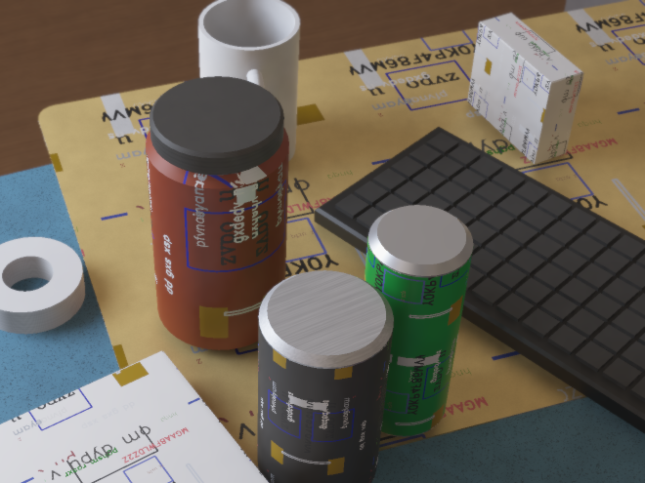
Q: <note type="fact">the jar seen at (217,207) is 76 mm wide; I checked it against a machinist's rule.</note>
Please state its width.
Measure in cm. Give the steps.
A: Actual size ≈ 7.6 cm (as stated)
Answer: 7.6 cm
